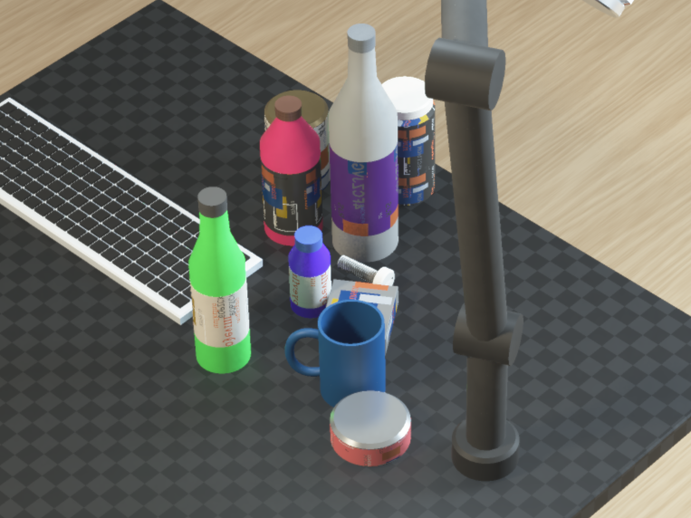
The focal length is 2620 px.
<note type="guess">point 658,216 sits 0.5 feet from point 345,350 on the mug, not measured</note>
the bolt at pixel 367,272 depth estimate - 9.6 feet
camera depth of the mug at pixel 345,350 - 9 feet
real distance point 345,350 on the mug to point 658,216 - 4.5 feet
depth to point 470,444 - 8.9 feet
